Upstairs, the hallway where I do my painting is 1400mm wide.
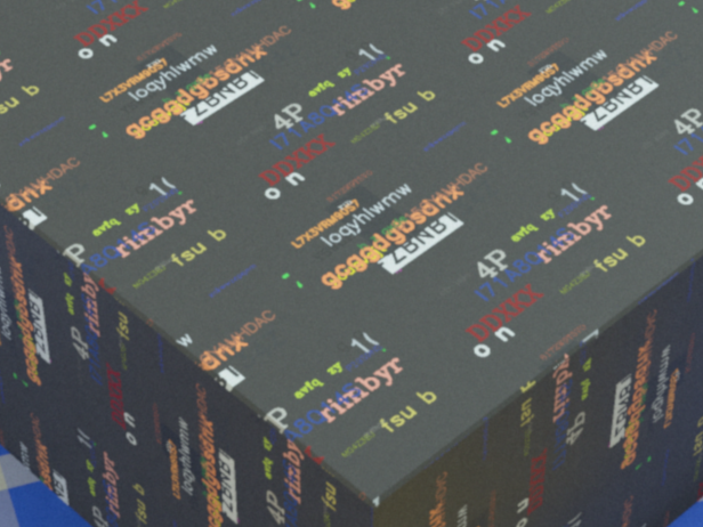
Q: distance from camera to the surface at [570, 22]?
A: 559mm.
